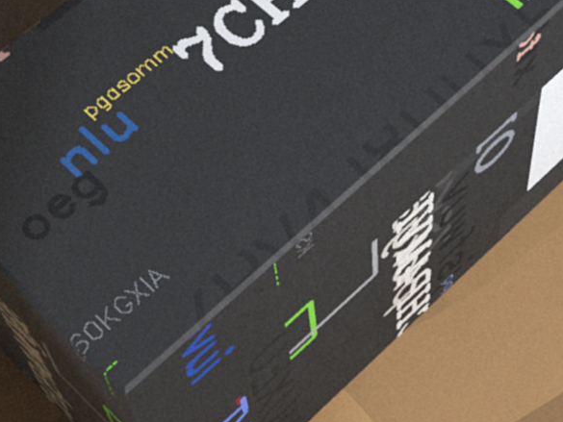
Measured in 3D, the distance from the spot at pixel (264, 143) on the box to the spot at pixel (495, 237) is 9 centimetres.
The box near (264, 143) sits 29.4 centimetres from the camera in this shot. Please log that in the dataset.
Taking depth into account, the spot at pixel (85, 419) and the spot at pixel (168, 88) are 8.1 centimetres apart.
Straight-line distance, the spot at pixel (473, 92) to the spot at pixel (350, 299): 5.3 centimetres.
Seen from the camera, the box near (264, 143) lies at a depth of 29.4 centimetres.
